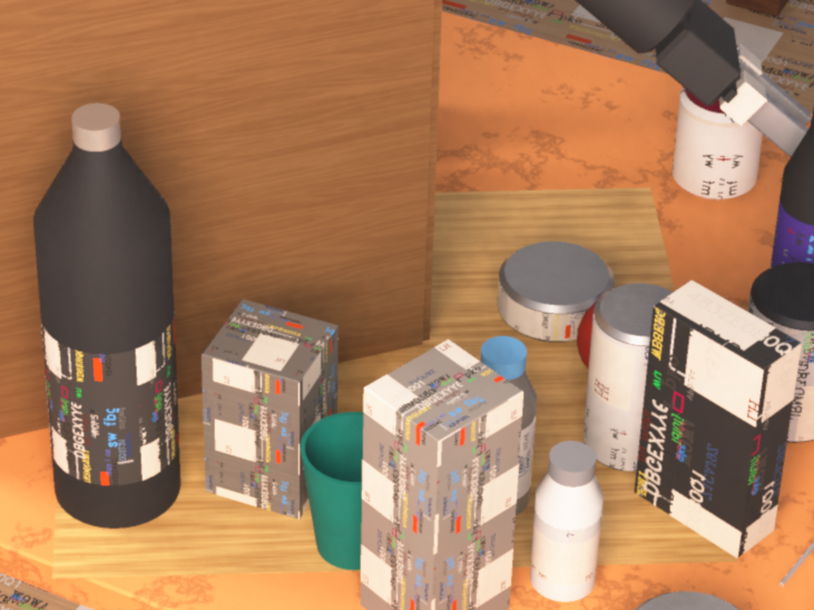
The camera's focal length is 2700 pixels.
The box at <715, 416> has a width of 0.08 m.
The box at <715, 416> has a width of 0.08 m.
